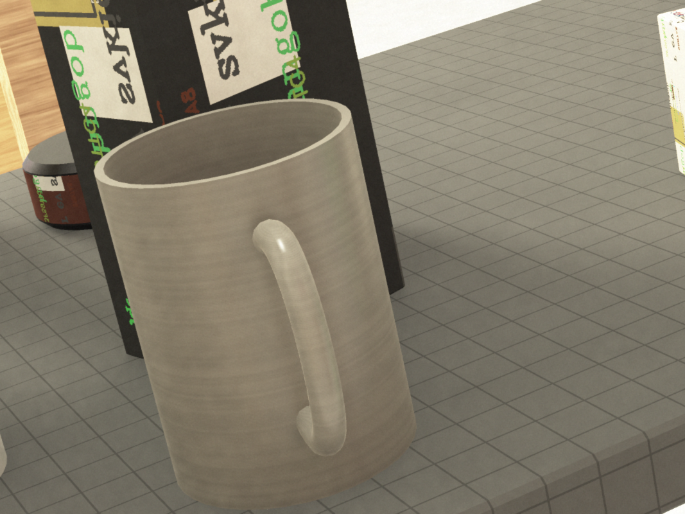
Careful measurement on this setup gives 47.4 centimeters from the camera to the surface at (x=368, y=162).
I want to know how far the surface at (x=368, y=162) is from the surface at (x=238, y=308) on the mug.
12.1 centimeters

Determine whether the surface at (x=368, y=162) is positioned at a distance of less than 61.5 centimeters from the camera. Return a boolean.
true

